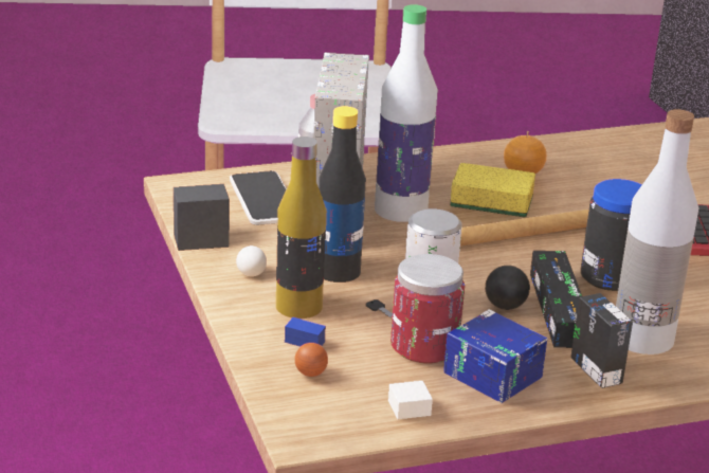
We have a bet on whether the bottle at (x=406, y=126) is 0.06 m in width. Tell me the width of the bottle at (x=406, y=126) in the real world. 0.07 m
